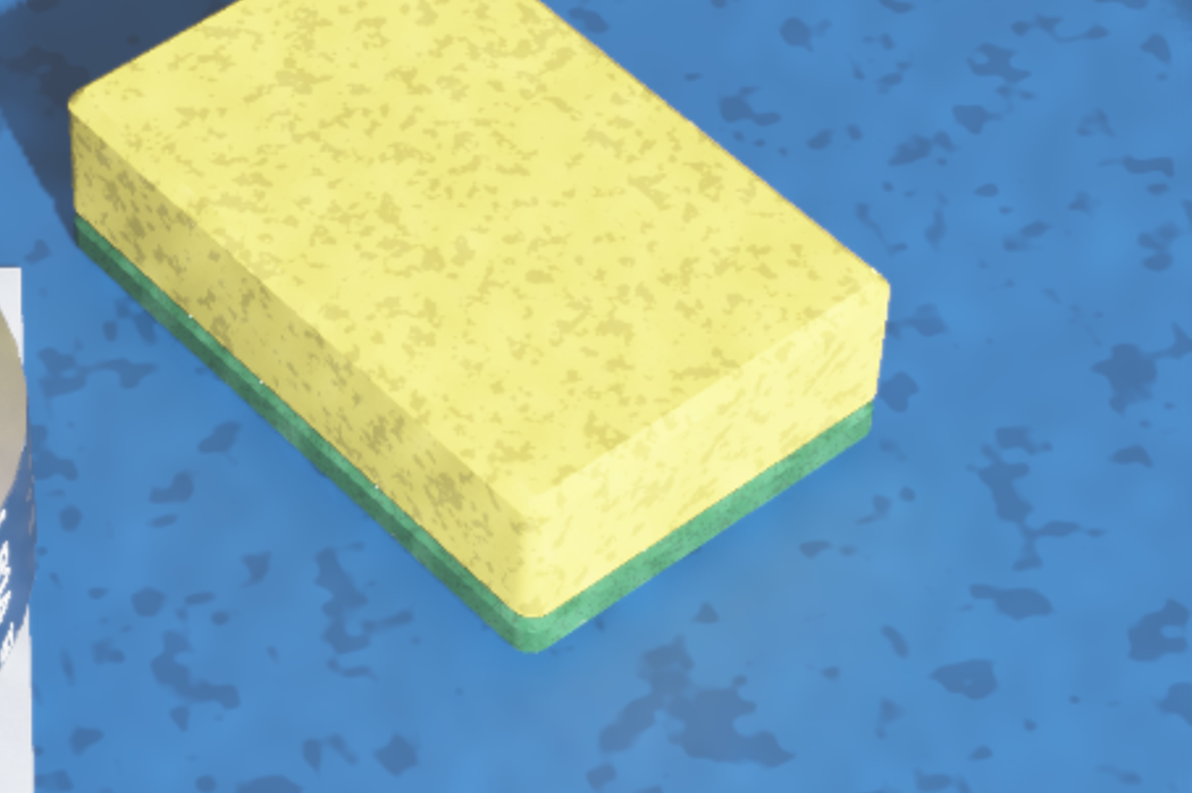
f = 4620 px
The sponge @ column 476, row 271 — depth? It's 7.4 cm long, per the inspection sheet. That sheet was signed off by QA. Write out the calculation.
True span = 7.4 cm (given)
Edges: (212, 16), (750, 510)
Span in pixels = sqrt((750 - 212)^2 + (510 - 16)^2) = 730 px
Depth = focal length * true span / span in pixels = 4620 * 7.4 / 730 = 46.8 cm
